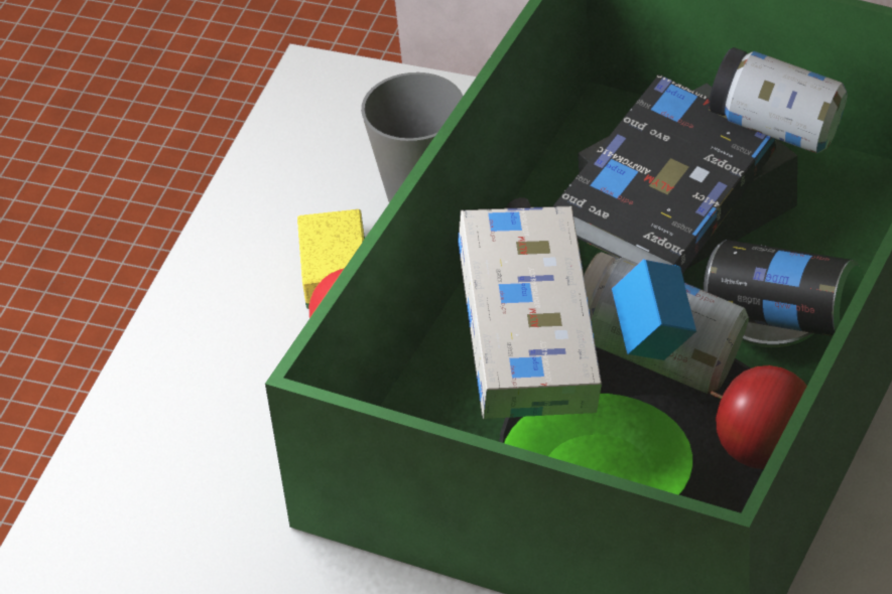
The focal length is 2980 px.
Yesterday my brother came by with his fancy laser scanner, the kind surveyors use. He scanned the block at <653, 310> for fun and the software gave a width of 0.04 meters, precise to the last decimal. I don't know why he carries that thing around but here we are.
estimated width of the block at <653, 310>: 0.04 meters
